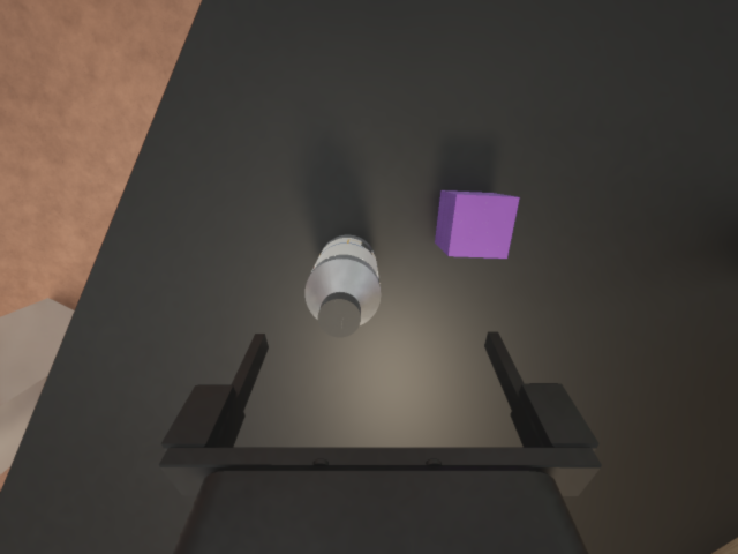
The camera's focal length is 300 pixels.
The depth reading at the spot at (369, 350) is 376 millimeters.
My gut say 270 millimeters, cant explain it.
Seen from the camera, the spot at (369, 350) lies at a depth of 376 millimeters.
